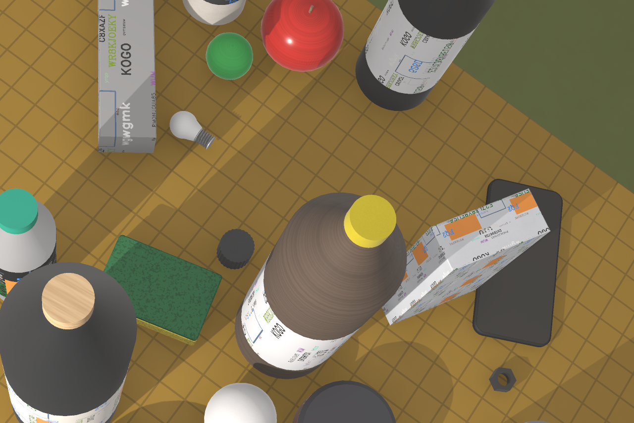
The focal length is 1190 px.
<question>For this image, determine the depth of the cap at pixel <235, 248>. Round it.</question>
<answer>40 inches.</answer>
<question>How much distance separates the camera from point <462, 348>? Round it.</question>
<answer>42 inches.</answer>
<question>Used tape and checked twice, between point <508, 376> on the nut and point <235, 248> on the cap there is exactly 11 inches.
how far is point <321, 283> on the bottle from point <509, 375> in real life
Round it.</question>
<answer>13 inches.</answer>
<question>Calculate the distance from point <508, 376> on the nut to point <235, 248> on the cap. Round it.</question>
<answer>11 inches.</answer>
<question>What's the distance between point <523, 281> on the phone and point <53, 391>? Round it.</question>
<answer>20 inches.</answer>
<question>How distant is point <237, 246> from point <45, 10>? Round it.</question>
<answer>12 inches.</answer>
